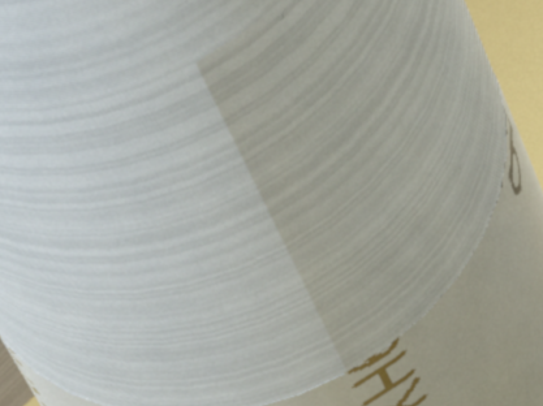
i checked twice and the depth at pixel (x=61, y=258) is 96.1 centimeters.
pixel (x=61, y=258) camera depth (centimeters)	96.1
